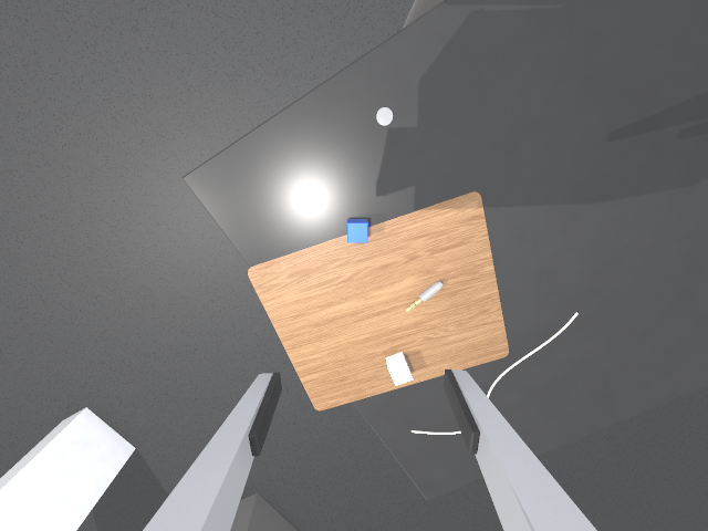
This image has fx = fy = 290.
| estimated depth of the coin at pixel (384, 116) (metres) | 0.36 |
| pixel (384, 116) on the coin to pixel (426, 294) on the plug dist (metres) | 0.249 |
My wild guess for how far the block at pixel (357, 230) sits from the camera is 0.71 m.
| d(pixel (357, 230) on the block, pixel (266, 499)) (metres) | 1.924 |
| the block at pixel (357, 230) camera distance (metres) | 0.381 |
